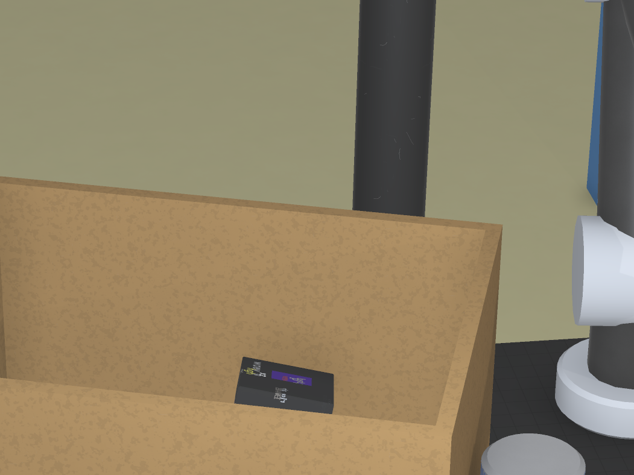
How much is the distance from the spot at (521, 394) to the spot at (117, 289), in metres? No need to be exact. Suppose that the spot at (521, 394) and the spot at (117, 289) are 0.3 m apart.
0.3 m

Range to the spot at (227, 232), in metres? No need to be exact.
1.4 m

